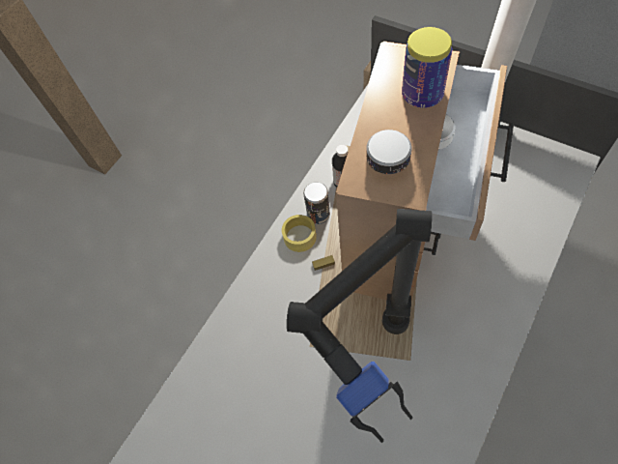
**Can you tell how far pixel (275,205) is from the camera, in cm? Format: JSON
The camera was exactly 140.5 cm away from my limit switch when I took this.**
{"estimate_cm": 264.8}

